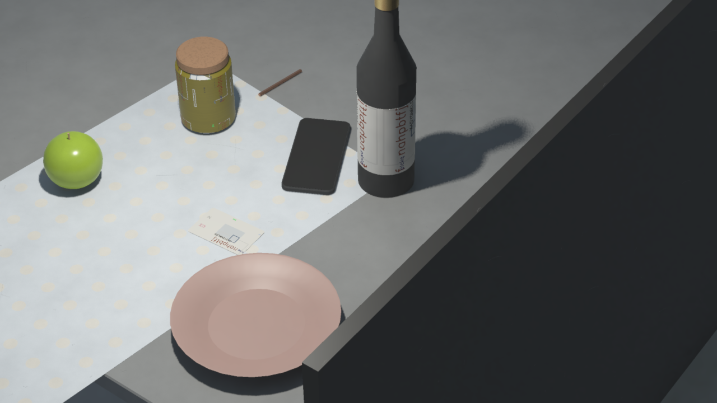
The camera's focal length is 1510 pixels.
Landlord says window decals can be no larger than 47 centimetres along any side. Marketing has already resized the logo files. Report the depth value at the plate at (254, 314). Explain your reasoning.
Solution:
True size ≈ 20.4 cm
Edge pixels: (170, 321), (340, 307)
Apparent size = √((340 − 170)² + (321 − 307)²) = 171 px
Depth = focal length × true size / apparent size = 1510 × 20.4 / 171 = 180.1 cm
